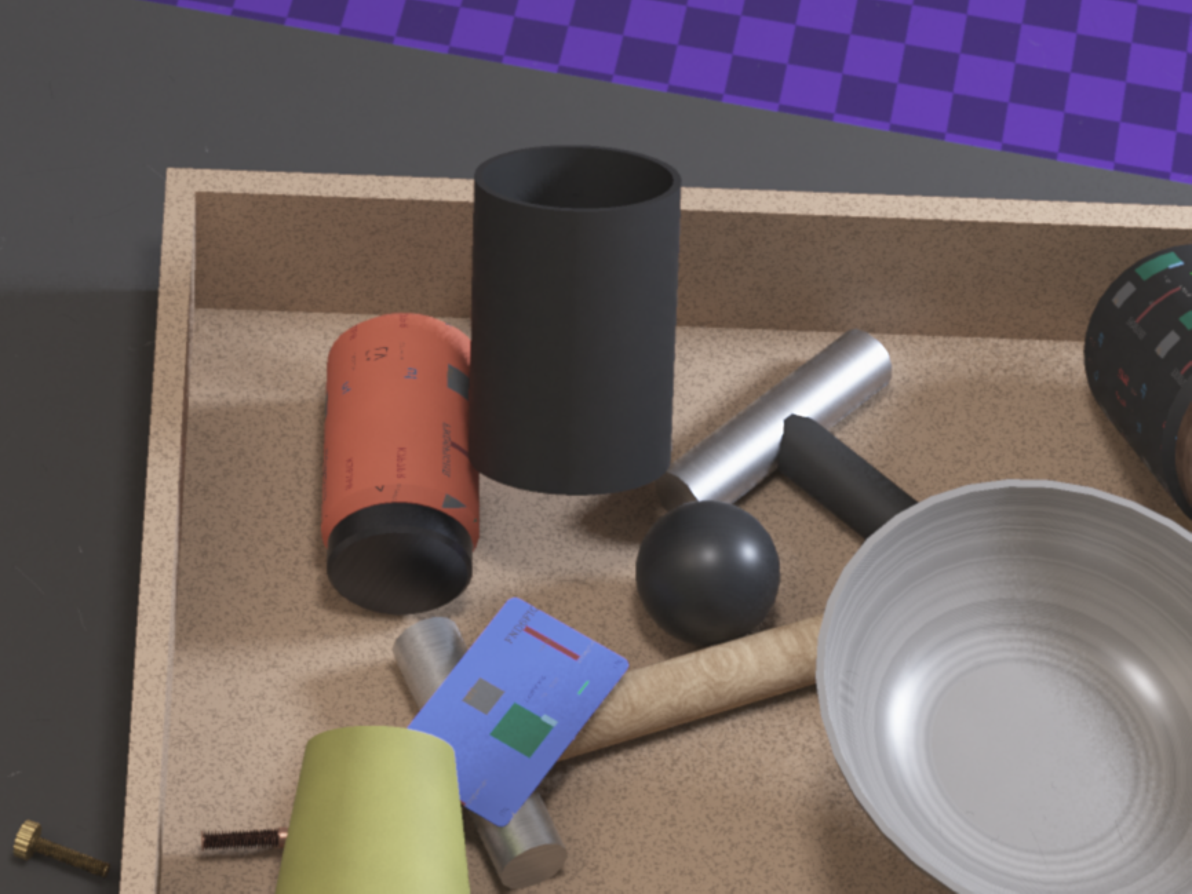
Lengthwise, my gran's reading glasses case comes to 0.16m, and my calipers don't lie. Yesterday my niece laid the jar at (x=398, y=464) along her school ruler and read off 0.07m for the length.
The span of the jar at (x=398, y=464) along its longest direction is 0.07m.
